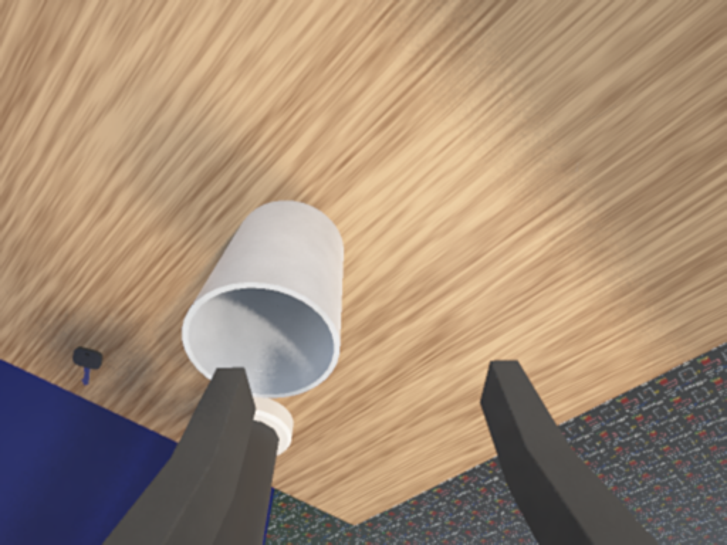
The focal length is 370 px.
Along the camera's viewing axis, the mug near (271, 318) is 28.1 centimetres out.
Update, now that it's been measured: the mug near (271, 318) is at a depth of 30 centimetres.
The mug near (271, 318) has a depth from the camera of 30 centimetres.
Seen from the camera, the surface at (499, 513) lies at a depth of 248.9 centimetres.
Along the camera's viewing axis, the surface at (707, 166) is 28.5 centimetres out.
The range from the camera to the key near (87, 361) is 37.2 centimetres.
